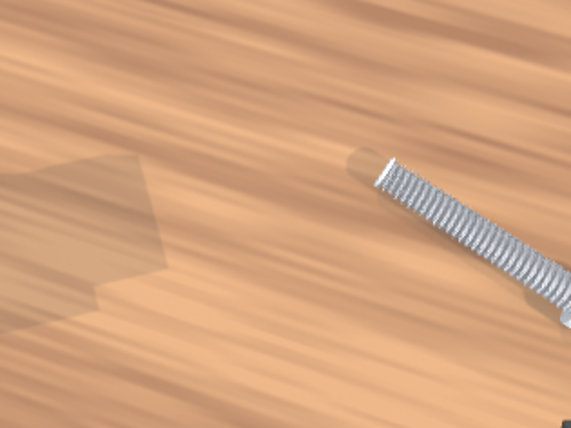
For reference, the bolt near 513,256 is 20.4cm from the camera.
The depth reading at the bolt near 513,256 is 20.4cm.
